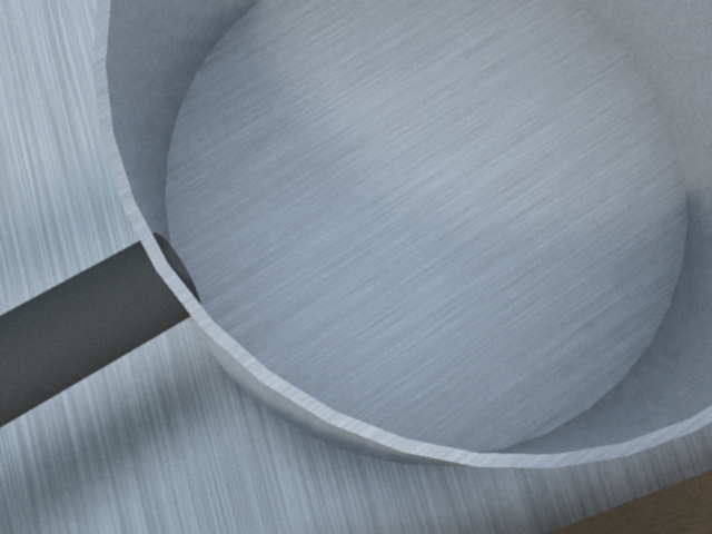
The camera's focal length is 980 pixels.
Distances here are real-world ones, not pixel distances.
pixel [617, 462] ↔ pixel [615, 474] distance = 0.4 cm.
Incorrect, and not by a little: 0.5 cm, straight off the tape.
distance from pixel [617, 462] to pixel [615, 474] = 0.5 cm.
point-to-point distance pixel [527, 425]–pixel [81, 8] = 25.6 cm.
